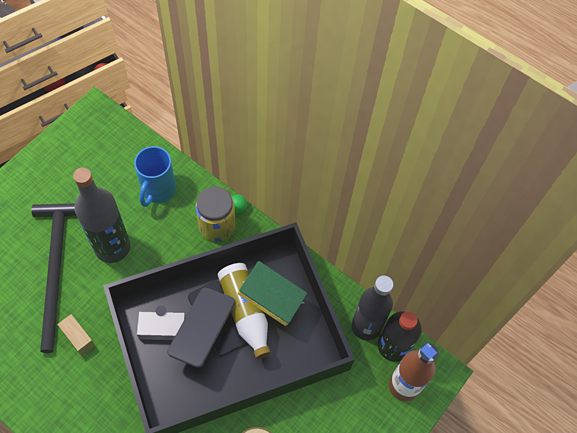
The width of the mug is 0.07 m.
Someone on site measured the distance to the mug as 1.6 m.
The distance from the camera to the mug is 1.6 m.
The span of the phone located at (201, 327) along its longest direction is 0.15 m.
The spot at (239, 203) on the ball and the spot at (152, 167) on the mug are 0.21 m apart.
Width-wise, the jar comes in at 0.07 m.
